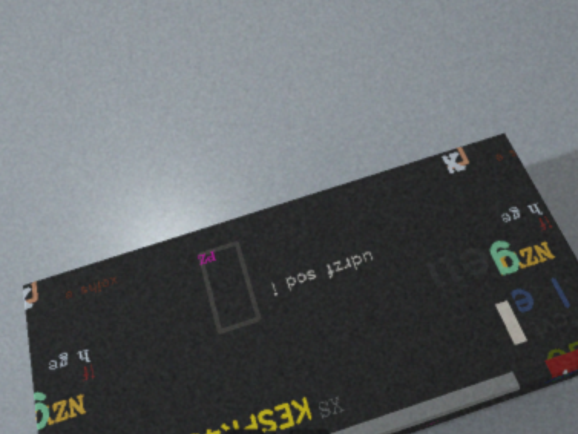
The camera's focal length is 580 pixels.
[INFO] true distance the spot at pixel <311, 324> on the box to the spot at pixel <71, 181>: 13.3 cm.
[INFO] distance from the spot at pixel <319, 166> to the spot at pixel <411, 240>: 7.4 cm.
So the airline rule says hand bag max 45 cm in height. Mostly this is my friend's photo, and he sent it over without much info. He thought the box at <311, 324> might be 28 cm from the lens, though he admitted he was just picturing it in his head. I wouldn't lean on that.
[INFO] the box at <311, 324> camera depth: 16.5 cm.
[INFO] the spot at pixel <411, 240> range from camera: 17.3 cm.
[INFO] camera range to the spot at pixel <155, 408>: 15.9 cm.
